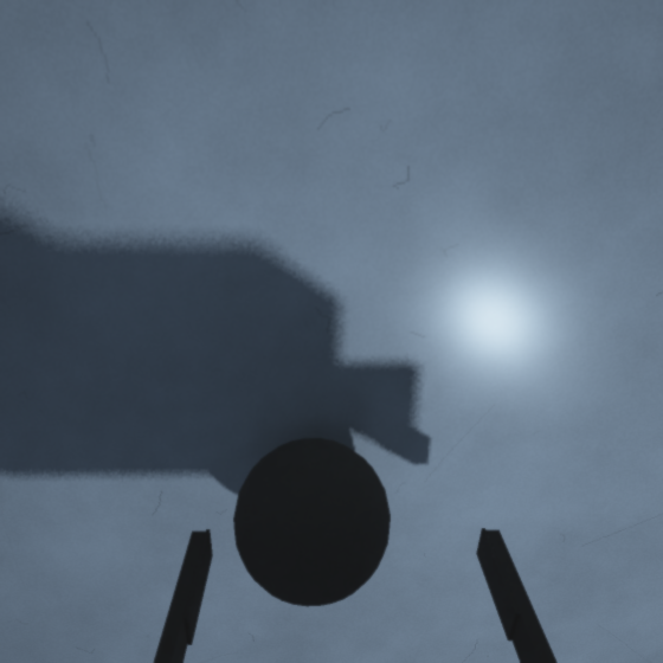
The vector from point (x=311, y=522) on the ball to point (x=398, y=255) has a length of 7.3 centimetres.
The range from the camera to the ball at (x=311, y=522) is 11.7 centimetres.
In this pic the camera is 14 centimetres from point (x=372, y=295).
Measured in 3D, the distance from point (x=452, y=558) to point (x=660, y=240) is 13 centimetres.
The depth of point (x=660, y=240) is 13.7 centimetres.
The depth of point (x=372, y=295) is 14 centimetres.
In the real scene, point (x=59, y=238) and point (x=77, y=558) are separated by 11.8 centimetres, point to point.
